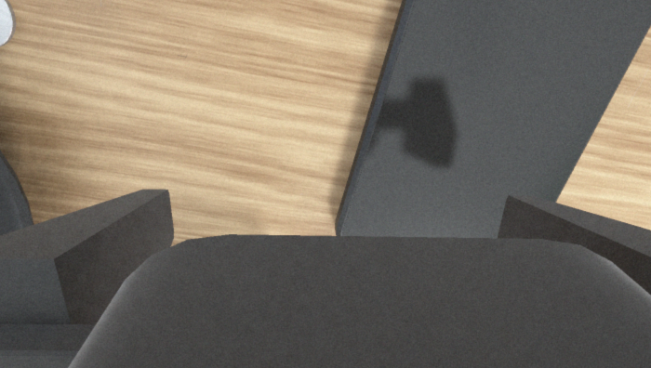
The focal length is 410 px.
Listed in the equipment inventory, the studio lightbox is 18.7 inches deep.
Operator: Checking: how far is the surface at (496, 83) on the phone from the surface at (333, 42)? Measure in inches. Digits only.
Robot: 2
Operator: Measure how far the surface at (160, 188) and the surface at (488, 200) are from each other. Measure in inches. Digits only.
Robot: 4.5
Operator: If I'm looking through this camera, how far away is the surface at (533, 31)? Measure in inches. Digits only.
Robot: 4.6
